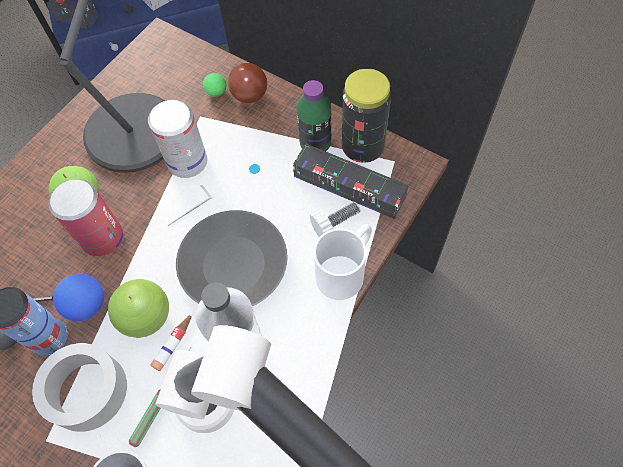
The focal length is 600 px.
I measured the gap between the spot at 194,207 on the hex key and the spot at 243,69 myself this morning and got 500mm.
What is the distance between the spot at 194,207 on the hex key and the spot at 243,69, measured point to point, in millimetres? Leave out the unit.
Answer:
500
